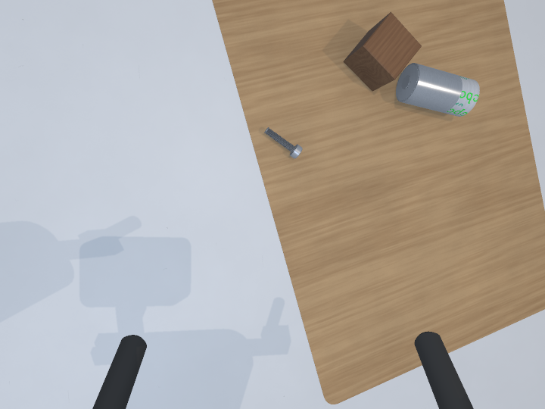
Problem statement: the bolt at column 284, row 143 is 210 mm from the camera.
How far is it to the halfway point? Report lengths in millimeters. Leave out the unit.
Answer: 105
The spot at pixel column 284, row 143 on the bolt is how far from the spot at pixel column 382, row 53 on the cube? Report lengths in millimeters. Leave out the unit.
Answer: 74
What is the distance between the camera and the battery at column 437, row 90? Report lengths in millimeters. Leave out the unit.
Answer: 213
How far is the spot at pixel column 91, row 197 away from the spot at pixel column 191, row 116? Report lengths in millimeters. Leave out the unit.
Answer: 70
